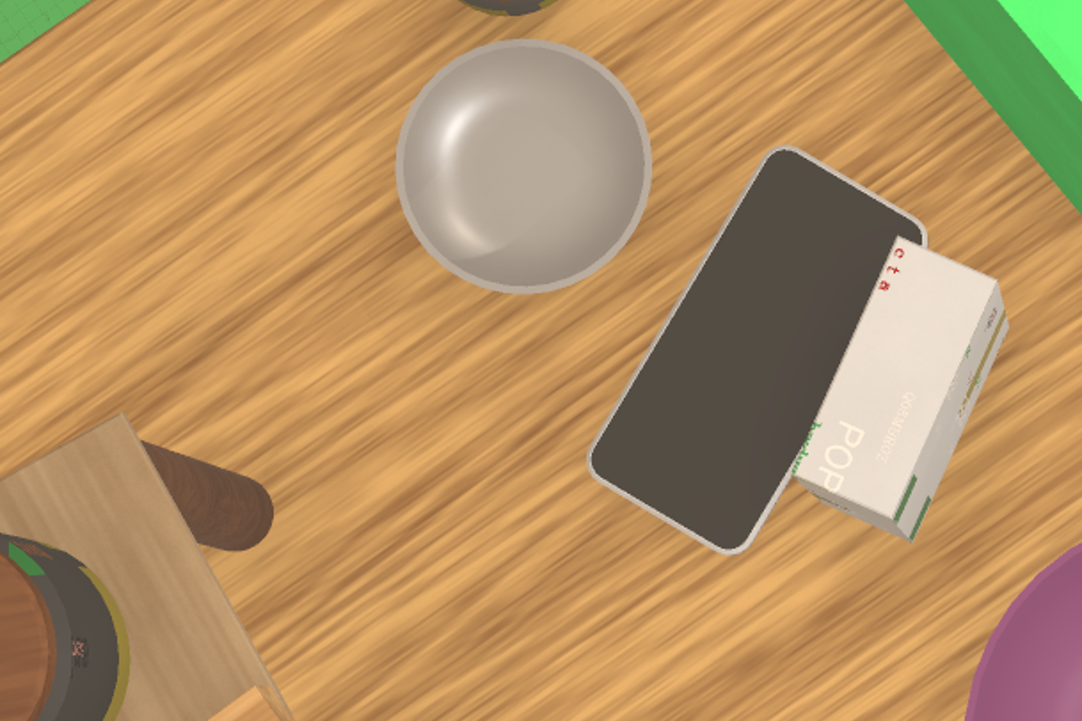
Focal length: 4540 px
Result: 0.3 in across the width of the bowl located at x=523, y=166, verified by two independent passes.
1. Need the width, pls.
It looks closer to 0.3 feet, so I'd double-check that 0.3 in.
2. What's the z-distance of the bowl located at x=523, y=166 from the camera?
5.7 feet
